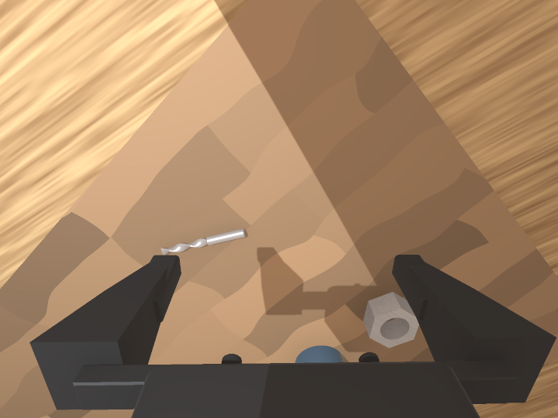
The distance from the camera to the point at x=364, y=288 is 287 millimetres.
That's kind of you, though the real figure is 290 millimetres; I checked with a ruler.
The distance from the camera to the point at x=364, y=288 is 290 millimetres.
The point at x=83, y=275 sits 274 millimetres from the camera.
